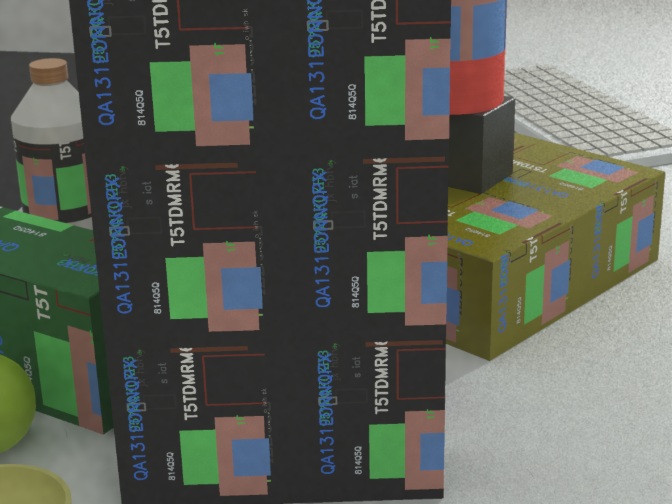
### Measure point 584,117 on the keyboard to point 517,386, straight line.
About 51.7 cm, straight-line.

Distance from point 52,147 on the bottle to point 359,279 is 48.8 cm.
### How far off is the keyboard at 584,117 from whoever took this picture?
140.6 cm.

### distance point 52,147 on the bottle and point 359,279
Straight line: 48.8 cm.

